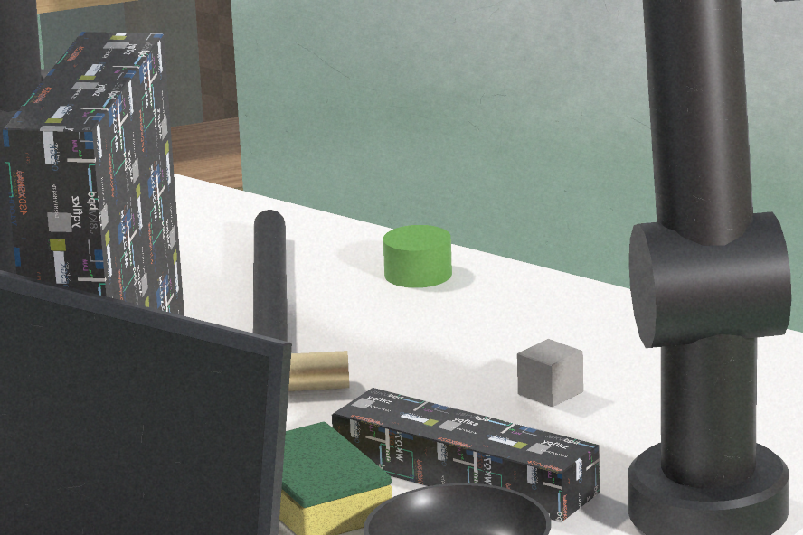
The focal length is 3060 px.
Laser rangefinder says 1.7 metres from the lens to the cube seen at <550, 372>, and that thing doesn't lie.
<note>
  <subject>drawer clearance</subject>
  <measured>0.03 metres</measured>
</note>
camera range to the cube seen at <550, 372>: 1.7 metres
